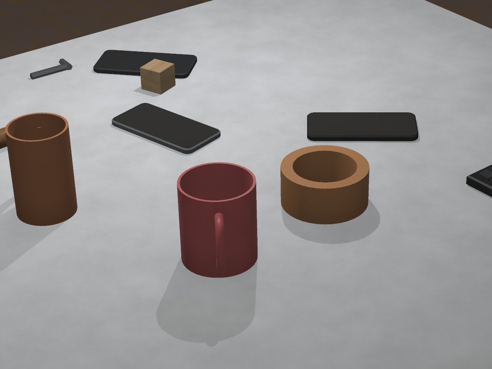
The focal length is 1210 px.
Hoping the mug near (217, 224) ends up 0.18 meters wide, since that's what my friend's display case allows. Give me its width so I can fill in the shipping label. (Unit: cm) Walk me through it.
Depth ≈ 130.3 cm
Endpoints: (179, 221), (256, 219)
Size in pixels = √((256 − 179)² + (221 − 219)²) = 77 px
True size = depth × size in pixels ÷ focal length = 130.3 × 77 ÷ 1210 = 8.3 cm
